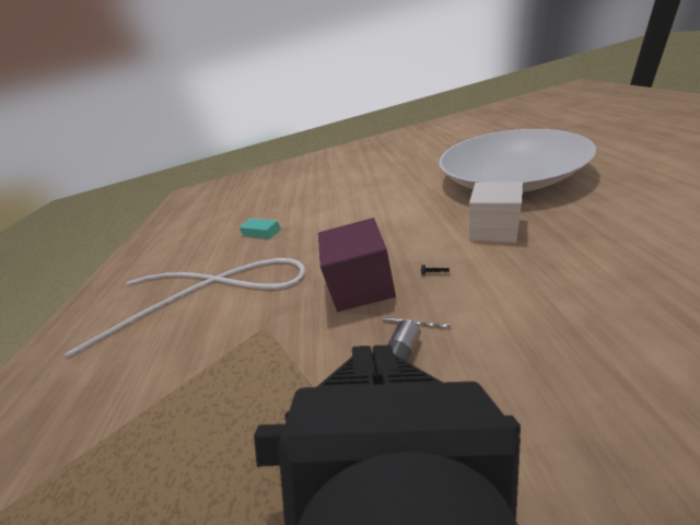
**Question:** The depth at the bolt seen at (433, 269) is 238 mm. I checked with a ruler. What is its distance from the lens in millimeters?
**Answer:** 238 mm

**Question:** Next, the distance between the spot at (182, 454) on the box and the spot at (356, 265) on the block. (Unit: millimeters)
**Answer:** around 137 mm

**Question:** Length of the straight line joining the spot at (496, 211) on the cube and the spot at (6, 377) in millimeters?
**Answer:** around 450 mm

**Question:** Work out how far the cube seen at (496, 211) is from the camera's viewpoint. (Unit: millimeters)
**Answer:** around 239 mm

